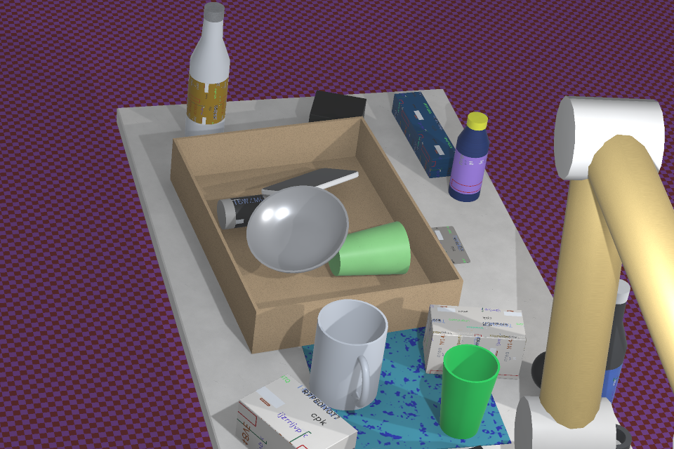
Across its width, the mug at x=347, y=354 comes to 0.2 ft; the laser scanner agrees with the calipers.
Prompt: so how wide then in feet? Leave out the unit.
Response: 0.2

